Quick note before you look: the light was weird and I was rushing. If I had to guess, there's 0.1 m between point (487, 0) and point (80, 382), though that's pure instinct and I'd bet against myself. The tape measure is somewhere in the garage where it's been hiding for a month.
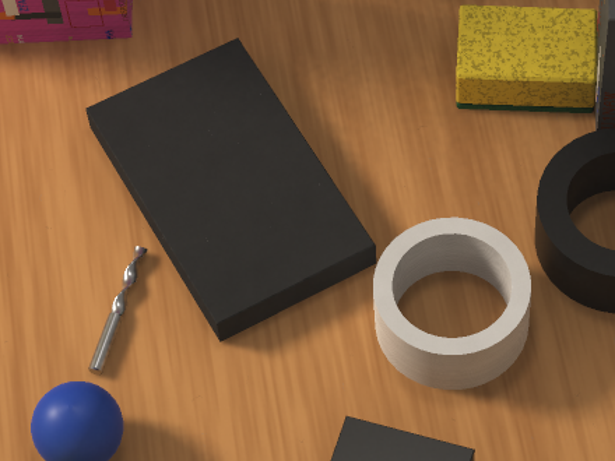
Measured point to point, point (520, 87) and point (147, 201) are 0.3 m apart.
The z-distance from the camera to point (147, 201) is 1.5 m.
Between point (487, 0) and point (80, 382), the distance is 0.4 m.
